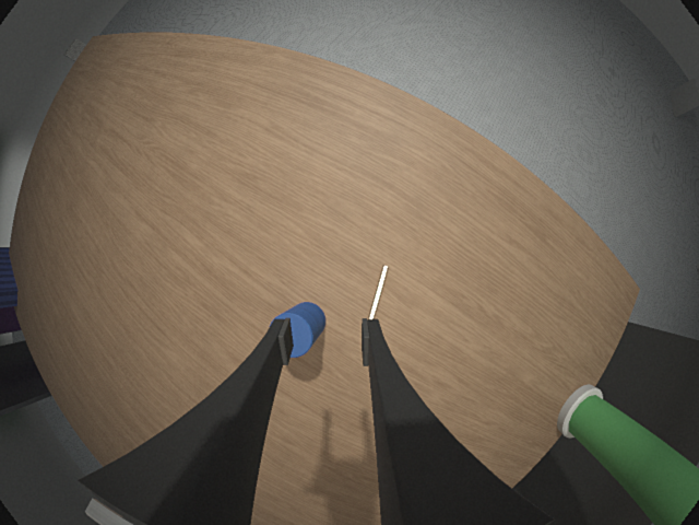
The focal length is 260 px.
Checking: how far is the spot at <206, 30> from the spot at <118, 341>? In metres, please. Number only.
1.904
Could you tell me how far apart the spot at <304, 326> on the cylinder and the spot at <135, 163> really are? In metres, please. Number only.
0.41
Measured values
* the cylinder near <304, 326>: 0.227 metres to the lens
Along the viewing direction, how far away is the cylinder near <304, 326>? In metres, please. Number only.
0.227
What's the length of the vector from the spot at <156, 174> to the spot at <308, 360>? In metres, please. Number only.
0.359
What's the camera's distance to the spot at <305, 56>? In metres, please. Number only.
0.293
